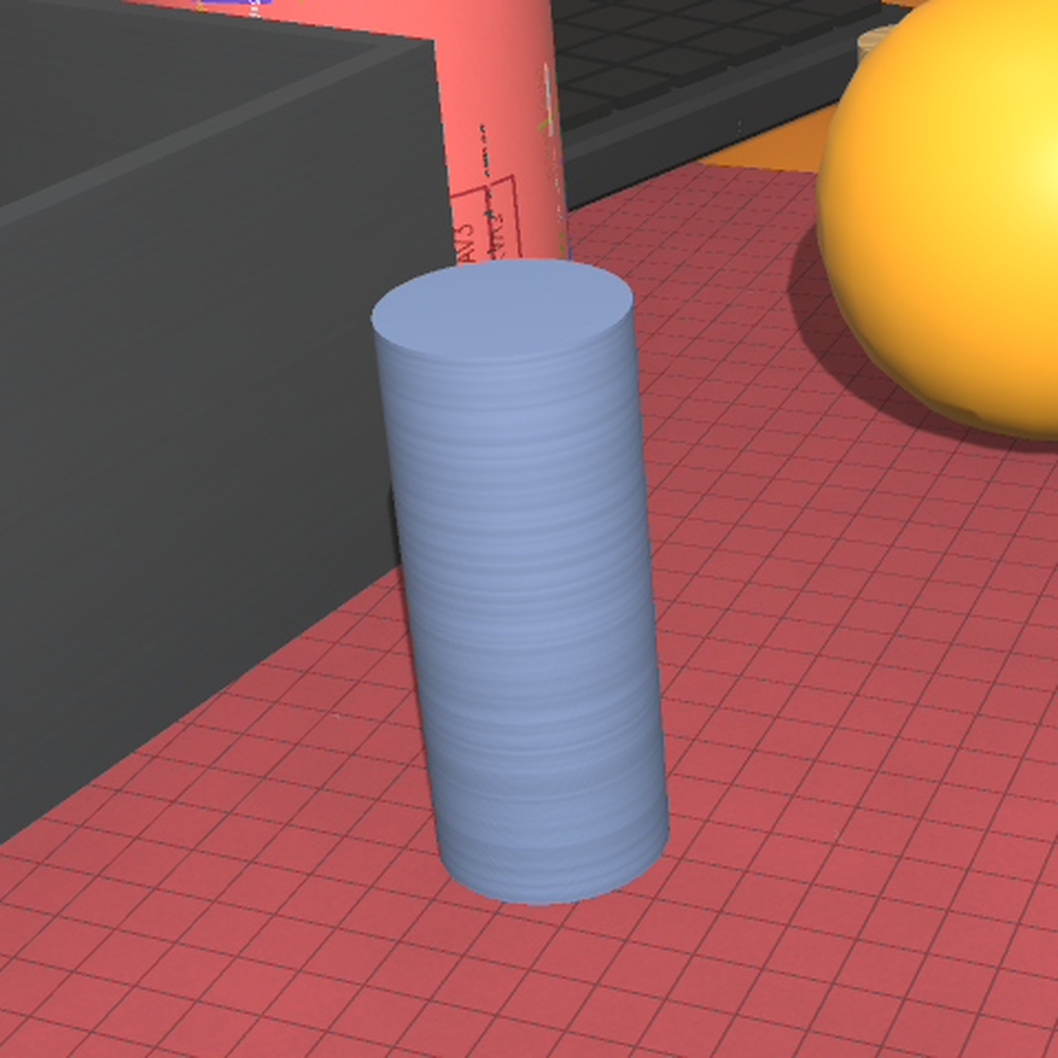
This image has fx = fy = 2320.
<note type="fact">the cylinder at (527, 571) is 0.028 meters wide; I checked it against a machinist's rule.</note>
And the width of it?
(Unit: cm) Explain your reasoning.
Actual size = 2.8 cm (your figure)
Answer: 2.8 cm
